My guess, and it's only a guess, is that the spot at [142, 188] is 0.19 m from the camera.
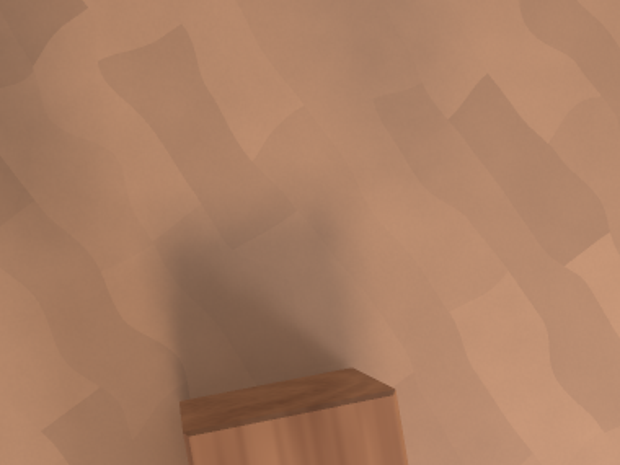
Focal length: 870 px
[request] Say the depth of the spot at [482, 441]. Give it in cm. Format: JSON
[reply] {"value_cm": 21.6}
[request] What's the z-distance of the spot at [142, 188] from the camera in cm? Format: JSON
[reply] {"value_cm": 20.5}
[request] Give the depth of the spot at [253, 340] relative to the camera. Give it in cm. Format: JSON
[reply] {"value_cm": 20.8}
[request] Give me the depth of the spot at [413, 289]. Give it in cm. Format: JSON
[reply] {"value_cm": 21.5}
